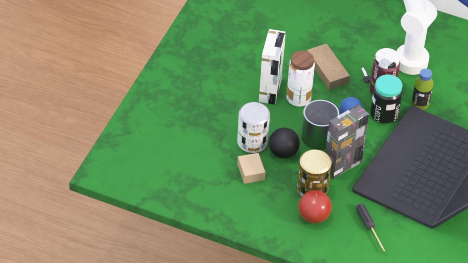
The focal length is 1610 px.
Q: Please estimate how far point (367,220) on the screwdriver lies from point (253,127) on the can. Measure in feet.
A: about 1.1 ft
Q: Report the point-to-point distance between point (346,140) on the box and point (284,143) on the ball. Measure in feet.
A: about 0.5 ft
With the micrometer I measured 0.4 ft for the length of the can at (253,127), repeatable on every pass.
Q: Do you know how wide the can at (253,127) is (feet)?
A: about 0.2 ft
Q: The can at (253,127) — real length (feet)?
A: 0.4 ft
